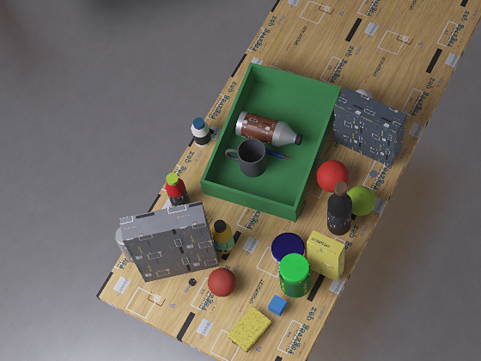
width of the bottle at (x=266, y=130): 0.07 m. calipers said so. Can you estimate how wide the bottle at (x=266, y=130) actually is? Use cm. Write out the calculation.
Actual span = 7.0 cm (from the question)
No estimate is needed, so the answer is 7.0 cm.
